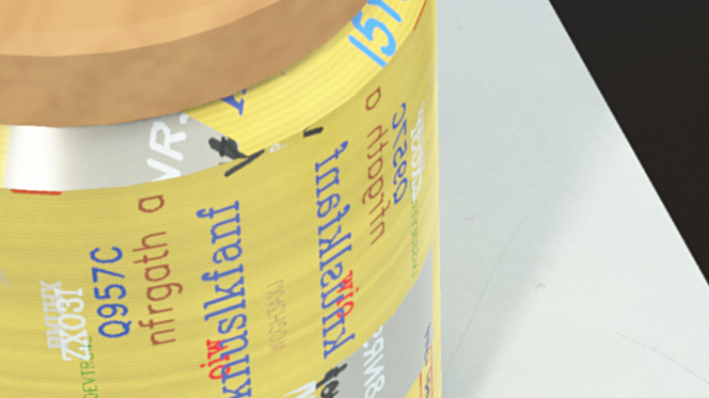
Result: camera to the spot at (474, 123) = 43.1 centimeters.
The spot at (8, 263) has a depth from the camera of 33.2 centimeters.
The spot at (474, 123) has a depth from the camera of 43.1 centimeters.
